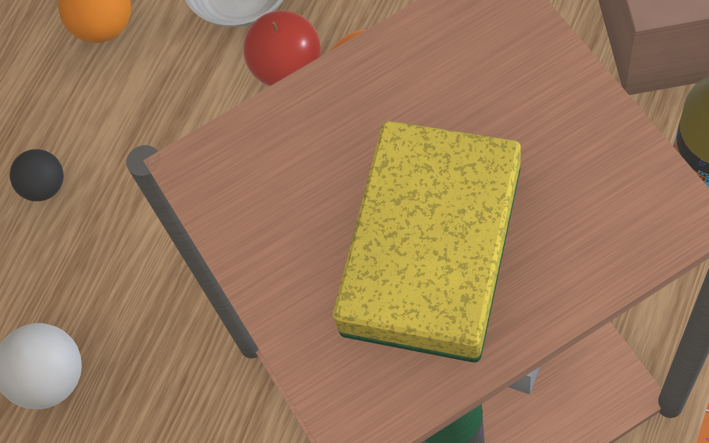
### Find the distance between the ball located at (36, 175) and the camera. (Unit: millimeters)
989 millimetres.

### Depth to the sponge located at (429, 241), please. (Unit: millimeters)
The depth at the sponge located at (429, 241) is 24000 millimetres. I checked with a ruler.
About 597 millimetres, going by the photo. Is 24000 millimetres a typo?

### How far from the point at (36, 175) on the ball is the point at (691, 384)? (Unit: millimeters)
528 millimetres.

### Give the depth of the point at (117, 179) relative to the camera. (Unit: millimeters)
1025 millimetres.

